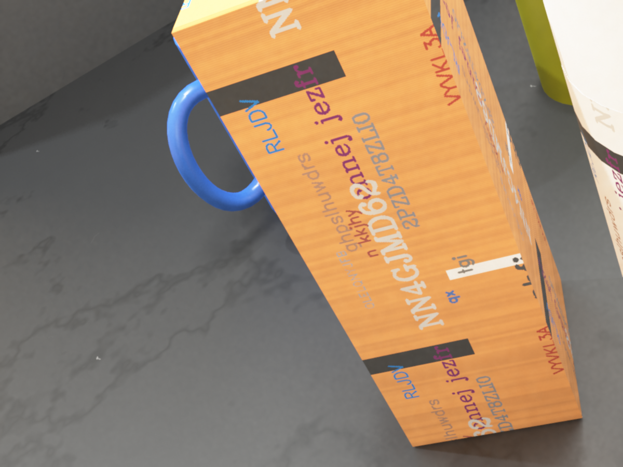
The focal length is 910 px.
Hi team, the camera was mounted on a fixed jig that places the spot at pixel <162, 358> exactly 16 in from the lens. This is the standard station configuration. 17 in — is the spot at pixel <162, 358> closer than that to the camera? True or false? True.
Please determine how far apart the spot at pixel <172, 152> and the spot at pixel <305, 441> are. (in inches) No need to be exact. Approximately 6 in.
